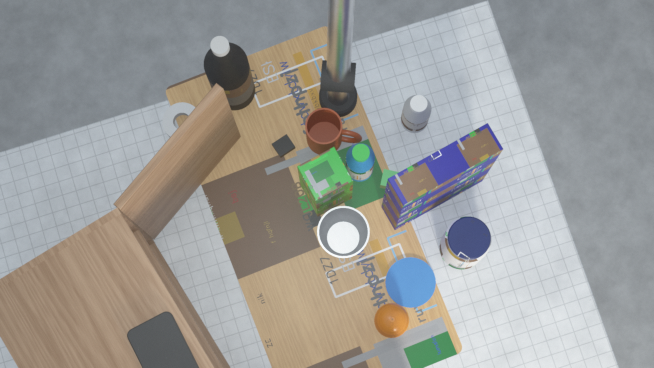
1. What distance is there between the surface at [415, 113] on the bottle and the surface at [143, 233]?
About 51 cm apart.
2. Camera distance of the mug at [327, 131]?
Close to 230 cm.
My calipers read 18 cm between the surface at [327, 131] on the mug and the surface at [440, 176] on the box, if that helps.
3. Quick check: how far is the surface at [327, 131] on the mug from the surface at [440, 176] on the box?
18 cm
